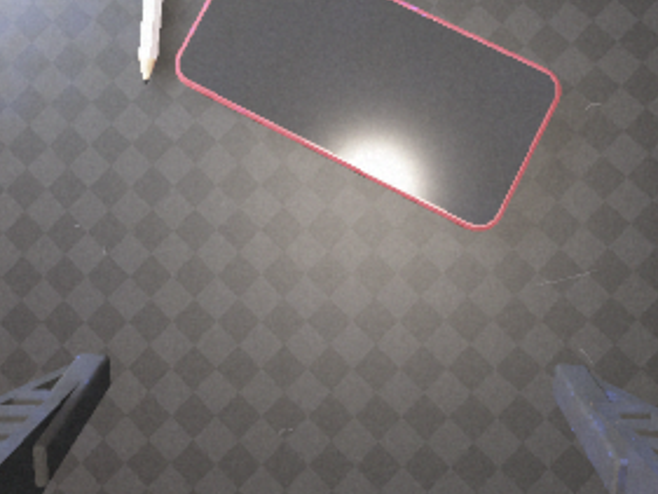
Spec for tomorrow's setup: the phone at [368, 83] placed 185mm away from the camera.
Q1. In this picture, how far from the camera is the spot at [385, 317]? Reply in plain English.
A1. 244mm from the camera.

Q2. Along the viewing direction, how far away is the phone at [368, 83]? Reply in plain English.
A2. Approximately 231mm.

